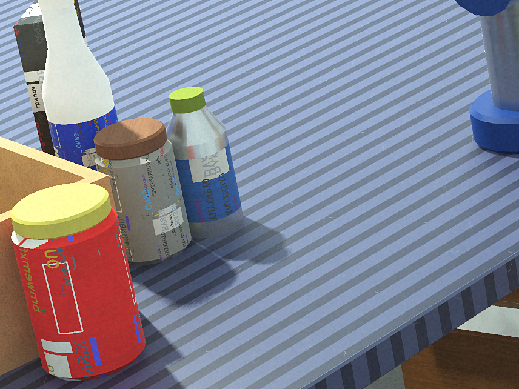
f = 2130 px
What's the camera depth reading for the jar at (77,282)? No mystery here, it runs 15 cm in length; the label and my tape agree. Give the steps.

Physical span = 15.0 cm (as stated)
Edge pixels: (54, 186), (100, 377)
Span in the image = √((100 - 54)² + (377 - 186)²) = 196 px
Depth = focal length · physical span / span in the image = 2130 · 15.0 / 196 = 163.0 cm
